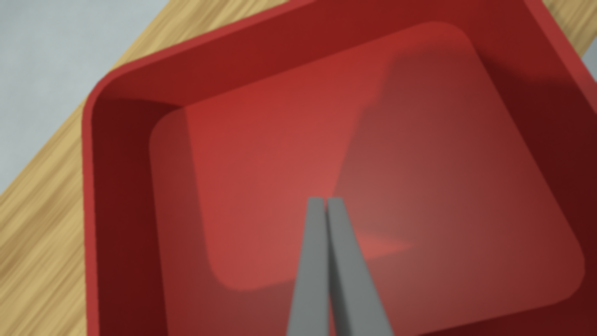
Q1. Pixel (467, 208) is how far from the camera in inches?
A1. Roughly 5.2 inches

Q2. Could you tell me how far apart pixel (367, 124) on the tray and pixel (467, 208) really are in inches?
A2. Roughly 2.3 inches

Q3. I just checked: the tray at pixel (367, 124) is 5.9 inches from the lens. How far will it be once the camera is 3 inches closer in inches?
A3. 2.9 inches

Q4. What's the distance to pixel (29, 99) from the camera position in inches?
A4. Roughly 8.2 inches

